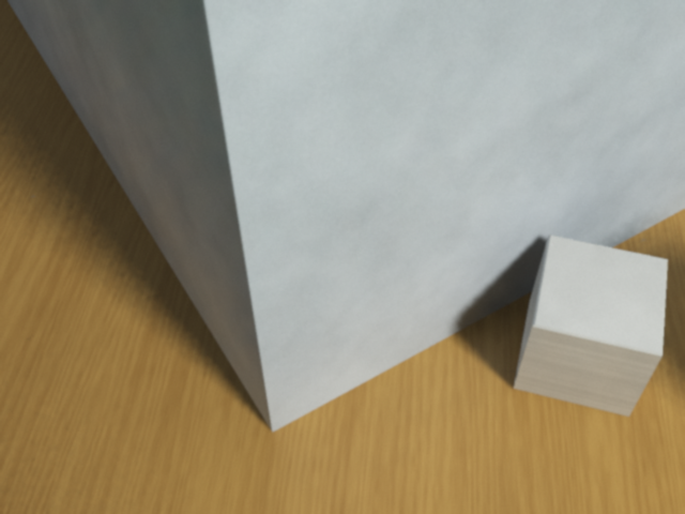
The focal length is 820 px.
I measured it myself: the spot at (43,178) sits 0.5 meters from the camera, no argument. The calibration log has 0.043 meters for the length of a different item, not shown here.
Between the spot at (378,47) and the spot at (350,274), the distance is 0.11 meters.
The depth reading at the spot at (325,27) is 0.24 meters.
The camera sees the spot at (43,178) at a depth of 0.5 meters.
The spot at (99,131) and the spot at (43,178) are 0.05 meters apart.
